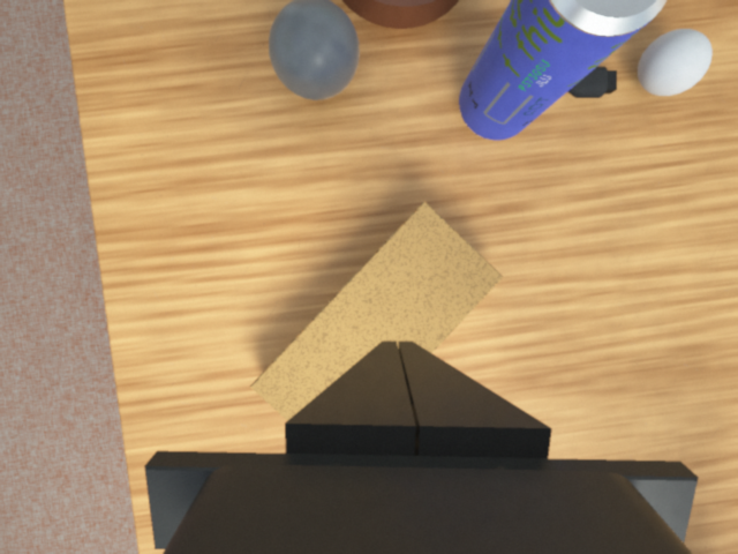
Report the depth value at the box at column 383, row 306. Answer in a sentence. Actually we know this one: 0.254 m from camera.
It's 0.254 m.

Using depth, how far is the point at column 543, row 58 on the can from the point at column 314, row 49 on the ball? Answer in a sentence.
I get 0.124 m.

